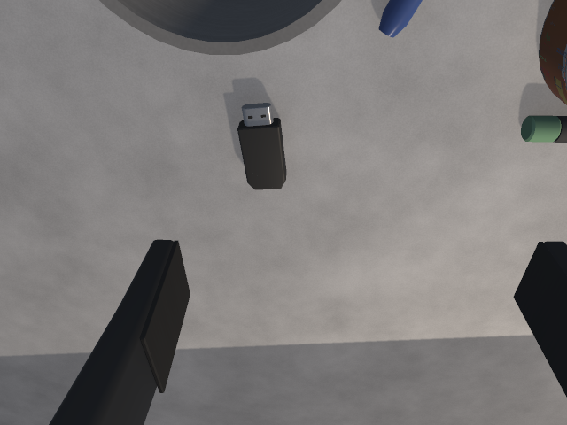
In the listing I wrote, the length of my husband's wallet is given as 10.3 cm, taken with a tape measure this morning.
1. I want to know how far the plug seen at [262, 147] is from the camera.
22.9 cm
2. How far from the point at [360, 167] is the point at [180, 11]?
15.5 cm
